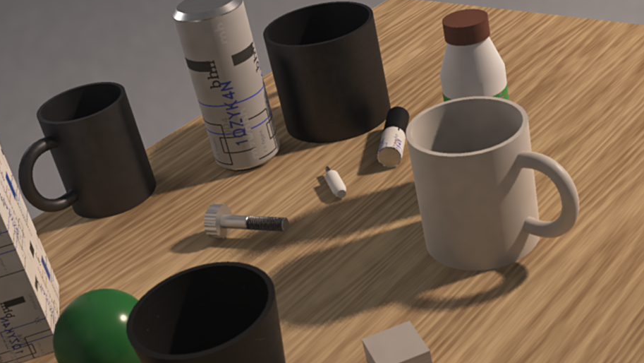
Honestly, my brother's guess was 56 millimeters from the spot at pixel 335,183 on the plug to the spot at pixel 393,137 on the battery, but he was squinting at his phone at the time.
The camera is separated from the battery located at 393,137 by 717 millimeters.
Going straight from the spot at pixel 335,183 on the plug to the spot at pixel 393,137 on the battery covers 62 millimeters.
